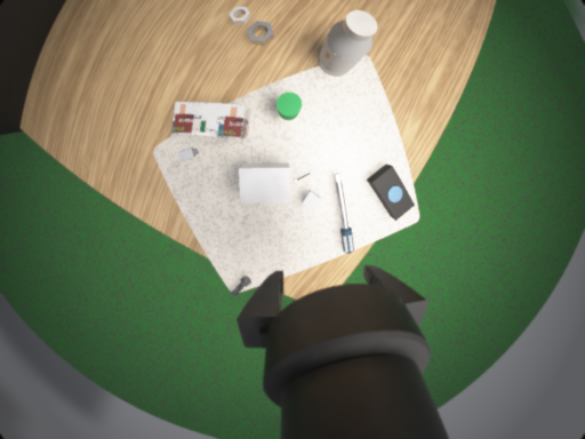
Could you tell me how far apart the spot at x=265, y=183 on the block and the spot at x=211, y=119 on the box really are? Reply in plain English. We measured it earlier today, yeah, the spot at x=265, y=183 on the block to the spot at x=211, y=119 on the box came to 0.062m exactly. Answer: Straight line: 0.062m.
